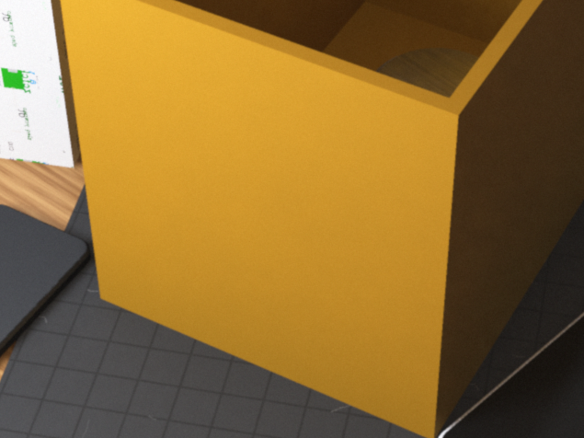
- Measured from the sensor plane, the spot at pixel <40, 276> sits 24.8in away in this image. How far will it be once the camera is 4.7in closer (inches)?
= 20.1
